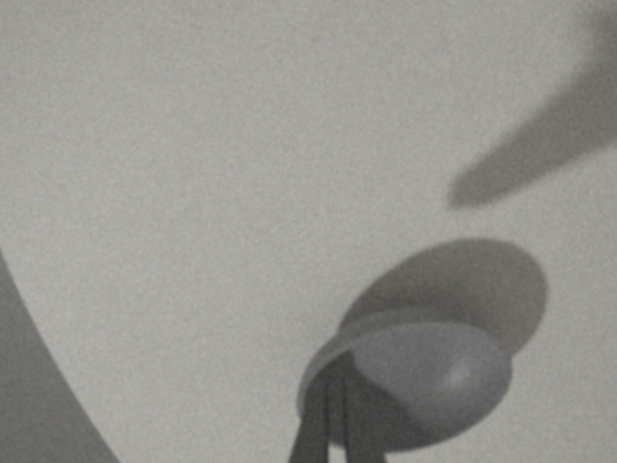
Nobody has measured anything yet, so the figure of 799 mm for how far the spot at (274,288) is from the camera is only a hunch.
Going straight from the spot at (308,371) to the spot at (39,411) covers 2111 mm.
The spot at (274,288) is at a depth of 179 mm.
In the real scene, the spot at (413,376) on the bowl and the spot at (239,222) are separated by 116 mm, point to point.
